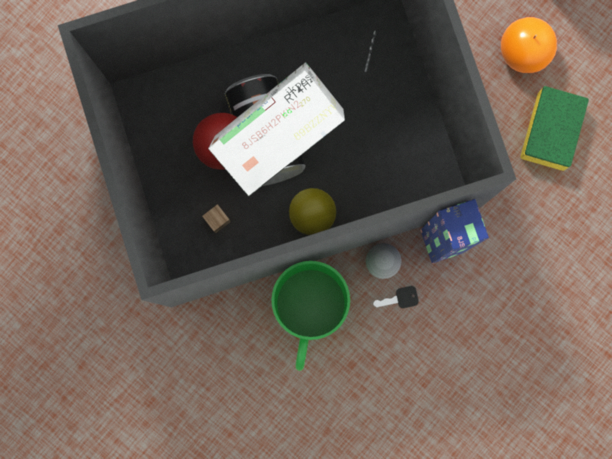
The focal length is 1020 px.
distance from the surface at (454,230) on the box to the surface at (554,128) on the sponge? ~258 millimetres
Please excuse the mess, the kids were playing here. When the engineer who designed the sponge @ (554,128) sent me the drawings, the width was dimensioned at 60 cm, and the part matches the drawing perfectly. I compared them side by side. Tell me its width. Roughly 60 millimetres. The 60 cm figure must have the wrong number or unit.
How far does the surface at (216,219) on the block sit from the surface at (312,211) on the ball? ~120 millimetres
